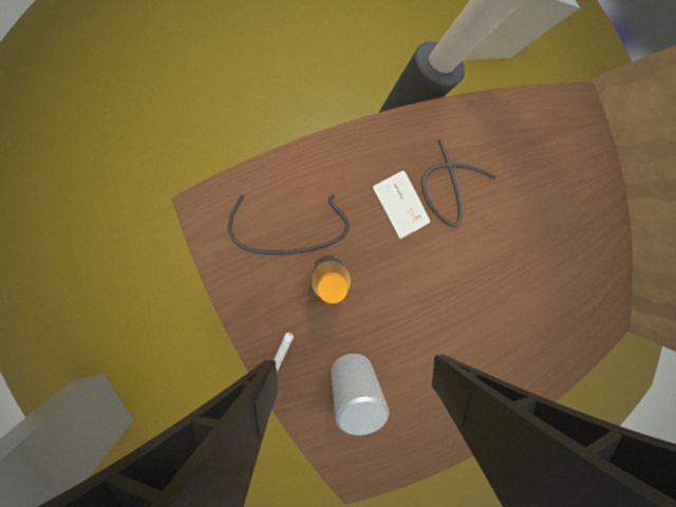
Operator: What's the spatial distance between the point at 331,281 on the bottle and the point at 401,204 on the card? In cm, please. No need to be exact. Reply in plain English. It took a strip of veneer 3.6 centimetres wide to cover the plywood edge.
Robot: The distance from the point at 331,281 on the bottle to the point at 401,204 on the card is 18 centimetres.
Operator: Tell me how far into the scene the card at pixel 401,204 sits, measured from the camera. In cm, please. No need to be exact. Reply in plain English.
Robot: The camera sees the card at pixel 401,204 at a depth of 38 centimetres.
